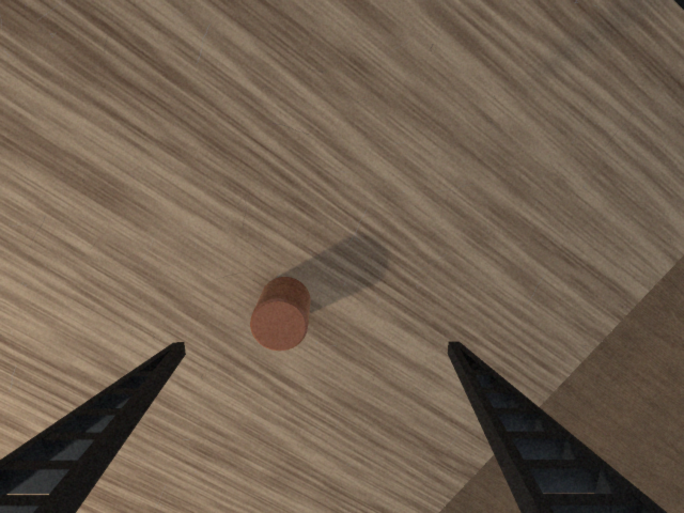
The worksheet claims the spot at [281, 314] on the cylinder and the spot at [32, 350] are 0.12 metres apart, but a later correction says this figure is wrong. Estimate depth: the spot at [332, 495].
about 0.311 metres
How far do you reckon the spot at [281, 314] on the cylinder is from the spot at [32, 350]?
about 0.182 metres
